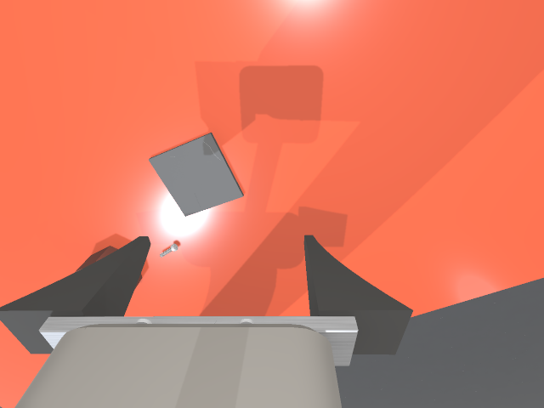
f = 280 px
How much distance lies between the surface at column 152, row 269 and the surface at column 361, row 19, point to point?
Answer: 8.9 in.
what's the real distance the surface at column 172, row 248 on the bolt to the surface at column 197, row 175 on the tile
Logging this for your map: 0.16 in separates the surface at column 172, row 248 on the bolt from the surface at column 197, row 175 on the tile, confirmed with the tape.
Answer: That 0.16 in doesn't fit this picture. I'd estimate 2.6 in.
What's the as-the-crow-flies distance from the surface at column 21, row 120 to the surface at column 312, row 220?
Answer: 7.8 in.
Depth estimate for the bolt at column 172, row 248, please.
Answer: 8.5 in.
